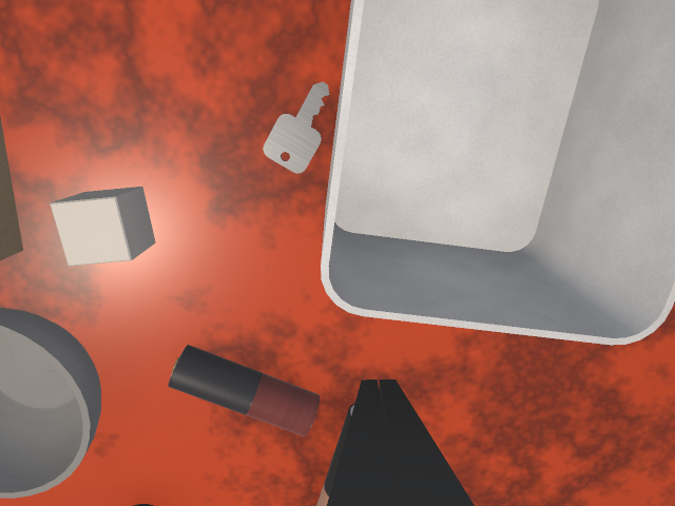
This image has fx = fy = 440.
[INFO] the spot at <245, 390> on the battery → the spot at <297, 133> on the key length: 0.12 metres
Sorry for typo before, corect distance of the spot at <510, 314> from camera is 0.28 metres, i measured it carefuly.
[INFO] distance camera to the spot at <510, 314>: 0.28 metres
